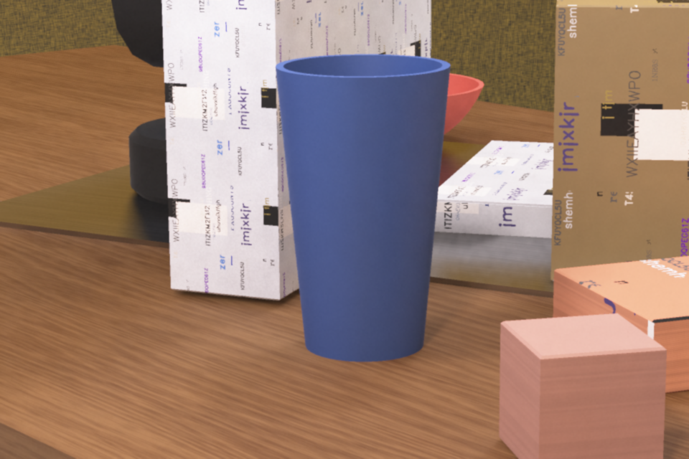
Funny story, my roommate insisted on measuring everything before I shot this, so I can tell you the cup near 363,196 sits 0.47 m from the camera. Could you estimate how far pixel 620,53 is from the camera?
It's 0.542 m away.
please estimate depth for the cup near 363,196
That's 0.47 m.
